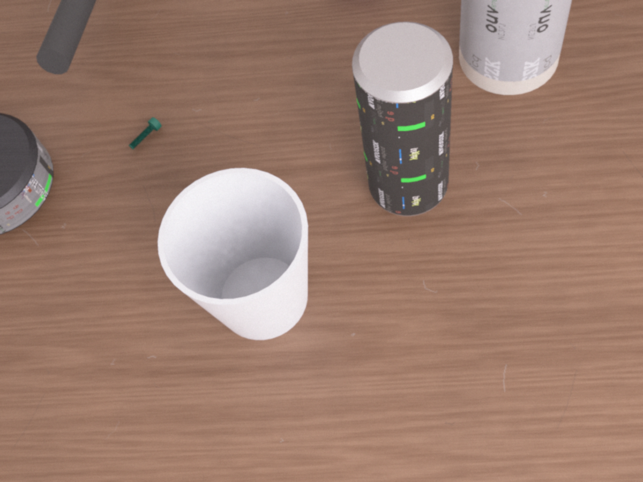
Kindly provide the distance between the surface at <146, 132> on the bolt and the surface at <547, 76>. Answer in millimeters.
~283 millimetres
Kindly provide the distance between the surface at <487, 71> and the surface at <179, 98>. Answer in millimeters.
~222 millimetres
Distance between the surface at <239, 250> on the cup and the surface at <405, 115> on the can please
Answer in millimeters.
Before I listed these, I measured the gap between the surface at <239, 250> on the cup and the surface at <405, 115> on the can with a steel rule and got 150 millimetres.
150 millimetres
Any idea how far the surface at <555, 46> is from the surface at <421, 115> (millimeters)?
~158 millimetres
